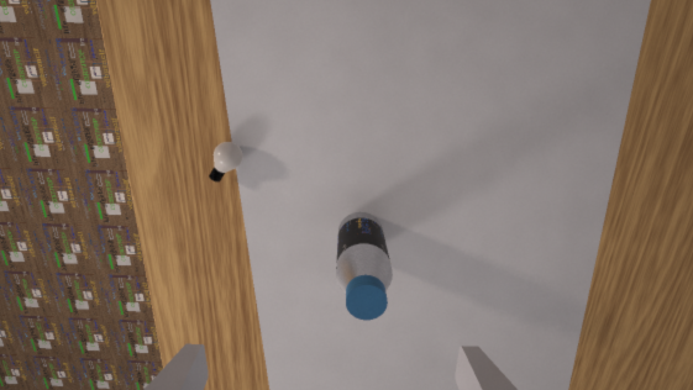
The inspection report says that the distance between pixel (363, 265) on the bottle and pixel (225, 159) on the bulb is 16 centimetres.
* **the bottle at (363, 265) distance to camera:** 27.6 centimetres
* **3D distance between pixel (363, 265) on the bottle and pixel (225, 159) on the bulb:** 16 centimetres
